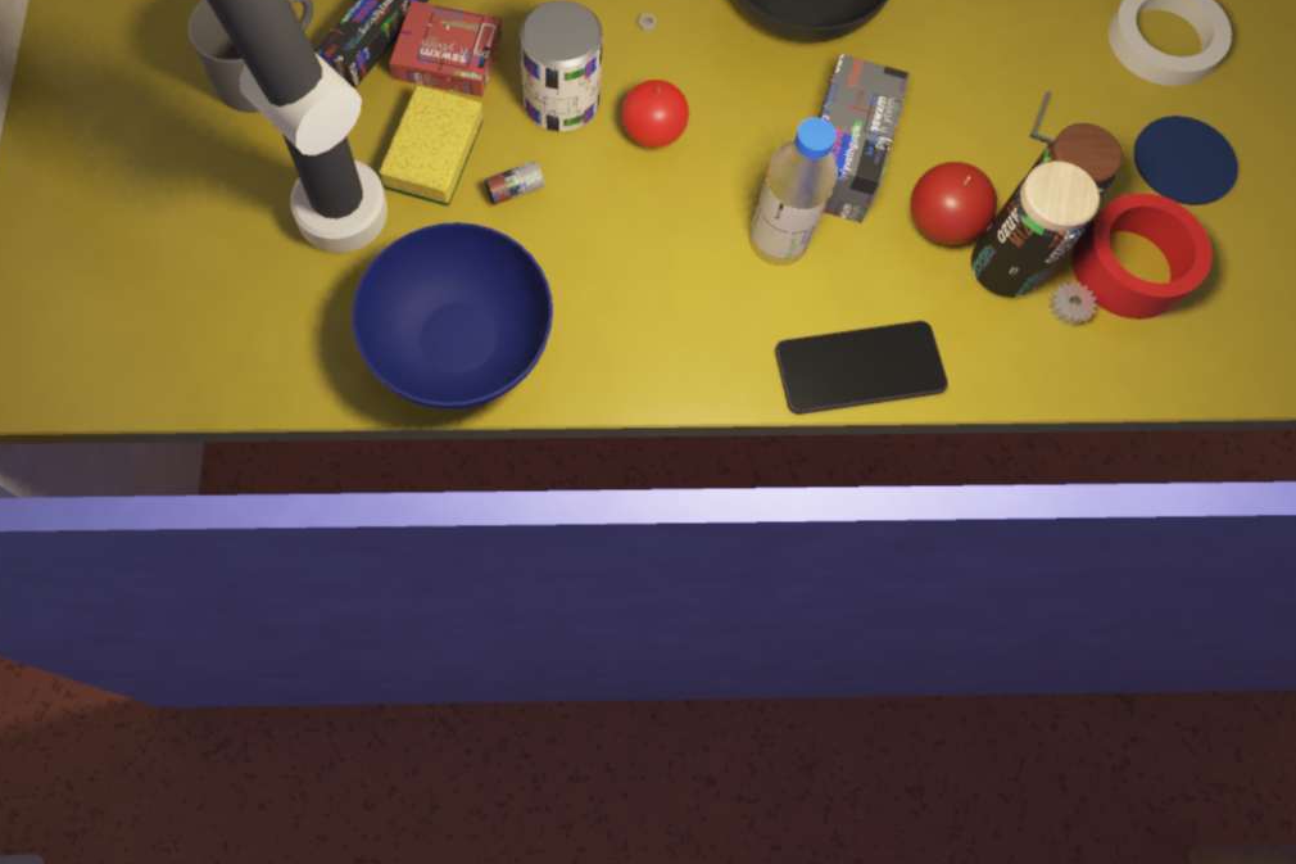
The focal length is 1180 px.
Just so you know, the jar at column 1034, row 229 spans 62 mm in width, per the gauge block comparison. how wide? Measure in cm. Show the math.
Actual size ~ 6.2 cm (as stated)
Answer: 6.2 cm
